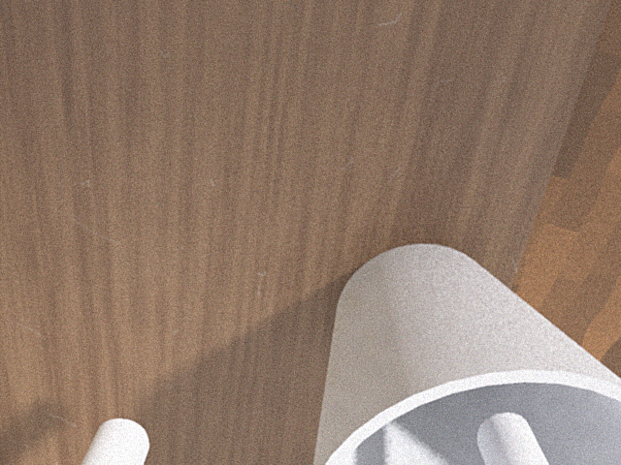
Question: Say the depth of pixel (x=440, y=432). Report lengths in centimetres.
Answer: 17.8 cm.

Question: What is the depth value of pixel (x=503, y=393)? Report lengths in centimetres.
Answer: 17.4 cm.

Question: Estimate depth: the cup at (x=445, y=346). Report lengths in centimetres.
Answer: 10.9 cm.

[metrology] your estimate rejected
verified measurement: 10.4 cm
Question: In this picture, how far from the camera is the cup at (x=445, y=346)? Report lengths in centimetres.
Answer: 10.4 cm.

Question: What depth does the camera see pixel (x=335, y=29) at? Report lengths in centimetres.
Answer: 14 cm.

